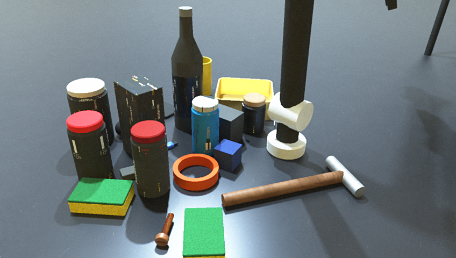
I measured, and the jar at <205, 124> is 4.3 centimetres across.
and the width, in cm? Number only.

4.3

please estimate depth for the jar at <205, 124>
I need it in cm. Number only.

56

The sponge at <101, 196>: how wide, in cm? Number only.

5.3

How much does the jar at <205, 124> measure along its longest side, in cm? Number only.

9.9

